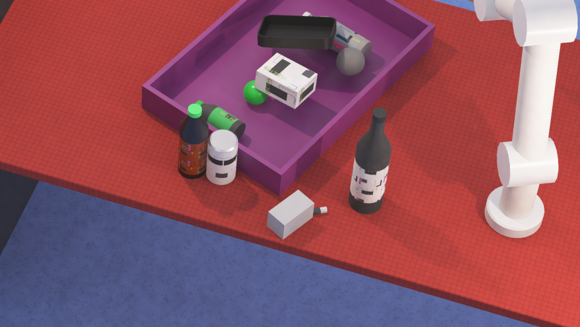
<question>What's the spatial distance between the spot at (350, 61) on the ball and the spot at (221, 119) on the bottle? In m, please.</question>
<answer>0.34 metres.</answer>
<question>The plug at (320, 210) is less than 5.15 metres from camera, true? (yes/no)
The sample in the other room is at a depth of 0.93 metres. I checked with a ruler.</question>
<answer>Yes.</answer>
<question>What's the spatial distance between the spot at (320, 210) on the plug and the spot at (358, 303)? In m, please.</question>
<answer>0.89 metres.</answer>
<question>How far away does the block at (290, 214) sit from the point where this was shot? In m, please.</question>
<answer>4.11 metres.</answer>
